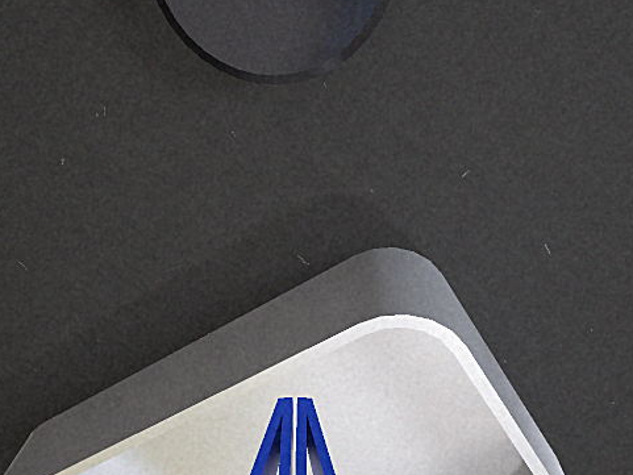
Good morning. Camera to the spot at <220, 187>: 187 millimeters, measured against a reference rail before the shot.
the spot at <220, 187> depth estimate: 187 millimeters
